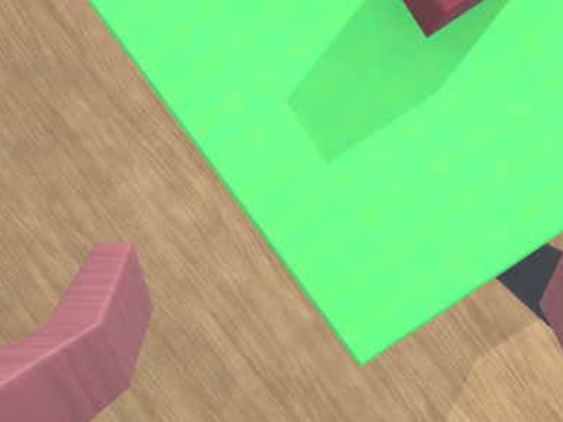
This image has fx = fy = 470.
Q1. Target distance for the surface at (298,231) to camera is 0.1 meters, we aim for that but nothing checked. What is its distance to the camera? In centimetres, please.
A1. 17.5

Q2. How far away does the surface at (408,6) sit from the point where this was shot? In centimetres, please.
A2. 15.4

